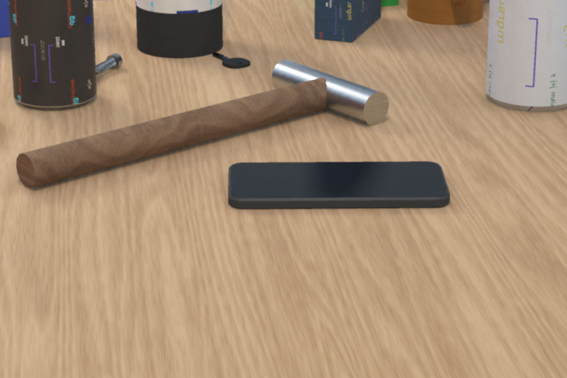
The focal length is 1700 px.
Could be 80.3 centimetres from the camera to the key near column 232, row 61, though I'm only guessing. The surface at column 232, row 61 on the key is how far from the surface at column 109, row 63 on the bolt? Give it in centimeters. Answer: 10.5
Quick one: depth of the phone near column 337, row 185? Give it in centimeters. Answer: 116.1
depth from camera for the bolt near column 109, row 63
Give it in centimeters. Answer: 142.9
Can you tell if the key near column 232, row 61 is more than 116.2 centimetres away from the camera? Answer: yes
